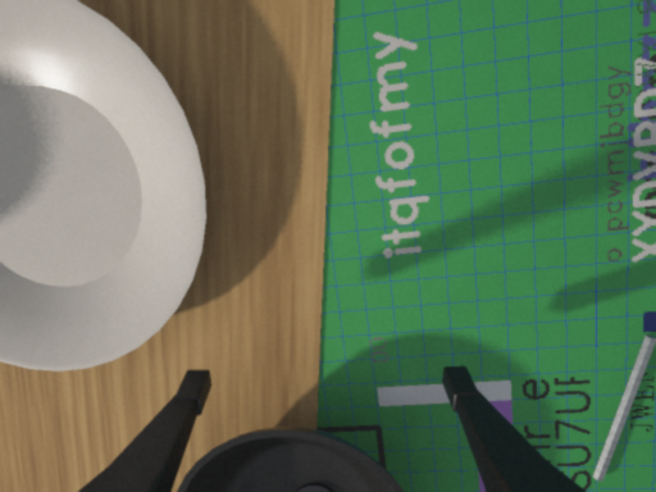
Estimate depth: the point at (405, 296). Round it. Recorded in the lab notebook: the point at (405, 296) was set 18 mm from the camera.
That 18 mm doesn't fit this picture. I'd estimate 18 cm.
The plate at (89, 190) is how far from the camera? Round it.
18 cm
